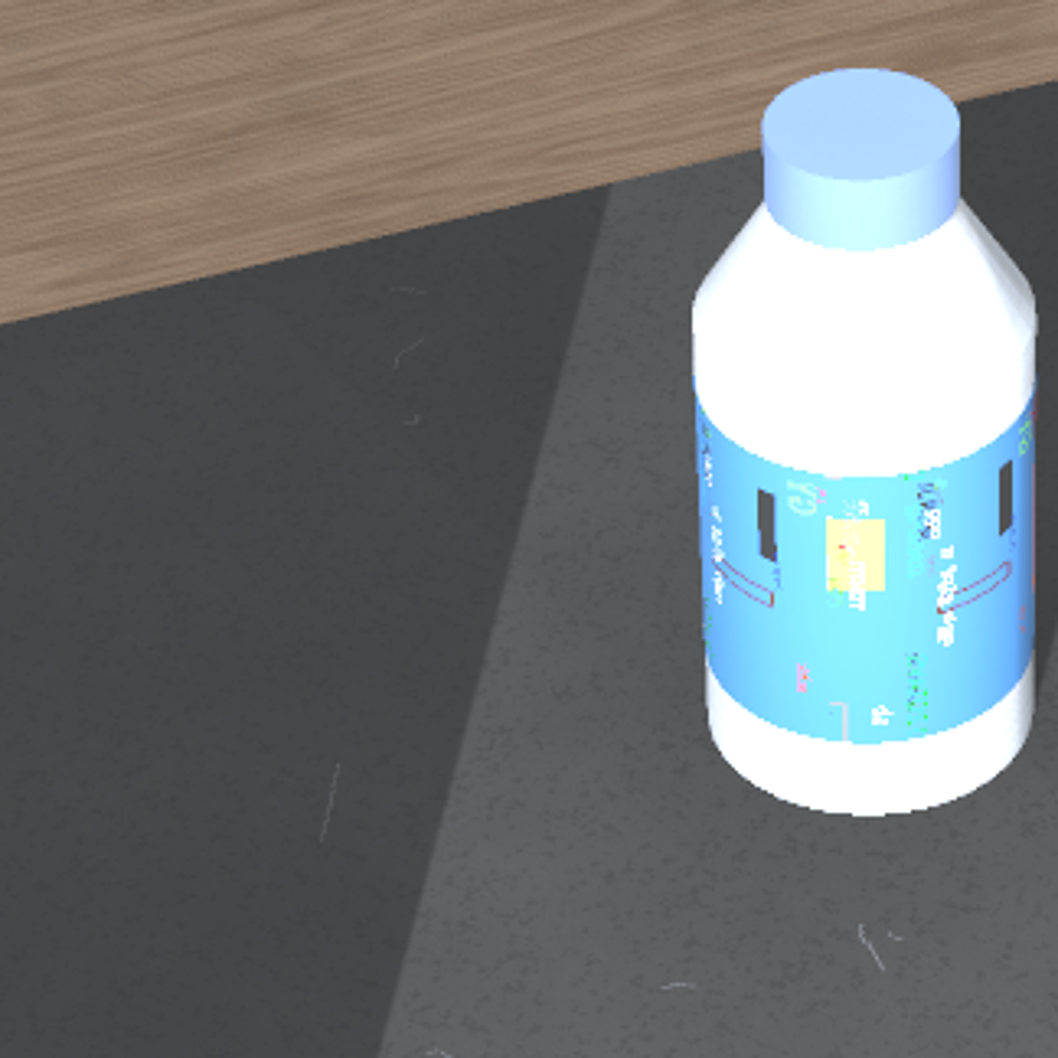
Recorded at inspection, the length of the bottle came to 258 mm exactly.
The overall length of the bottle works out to 258 mm.
